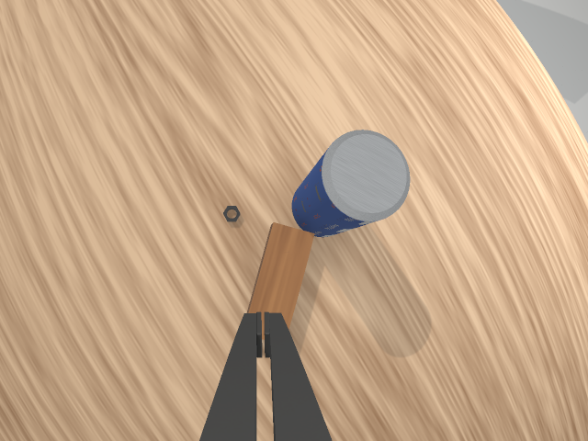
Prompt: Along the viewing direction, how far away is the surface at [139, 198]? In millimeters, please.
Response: 324 millimetres

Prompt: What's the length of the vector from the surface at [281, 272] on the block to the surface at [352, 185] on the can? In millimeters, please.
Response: 121 millimetres

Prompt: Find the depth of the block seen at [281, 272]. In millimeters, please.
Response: 308 millimetres

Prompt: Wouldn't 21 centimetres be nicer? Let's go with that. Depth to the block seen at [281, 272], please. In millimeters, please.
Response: 308 millimetres

